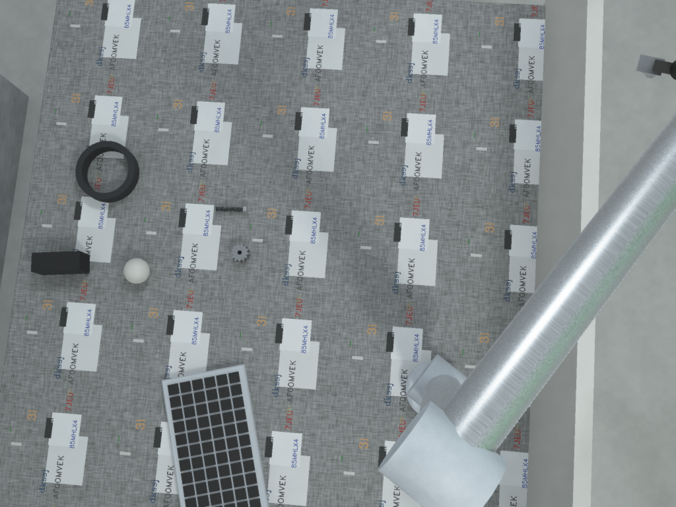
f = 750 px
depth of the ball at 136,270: 1.163 metres
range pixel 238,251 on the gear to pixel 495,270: 0.402 metres
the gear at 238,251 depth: 1.184 metres
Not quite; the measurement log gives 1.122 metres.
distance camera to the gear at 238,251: 1.122 metres
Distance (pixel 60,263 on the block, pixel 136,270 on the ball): 0.113 metres
